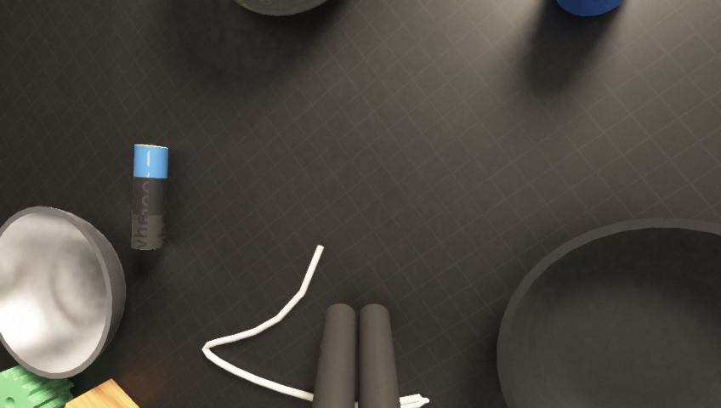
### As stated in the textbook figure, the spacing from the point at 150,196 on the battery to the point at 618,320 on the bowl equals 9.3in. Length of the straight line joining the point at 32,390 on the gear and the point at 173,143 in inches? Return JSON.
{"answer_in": 7}

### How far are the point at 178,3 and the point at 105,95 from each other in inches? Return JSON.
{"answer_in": 2.9}

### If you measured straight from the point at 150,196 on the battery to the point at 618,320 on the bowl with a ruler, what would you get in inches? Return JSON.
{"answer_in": 9.3}

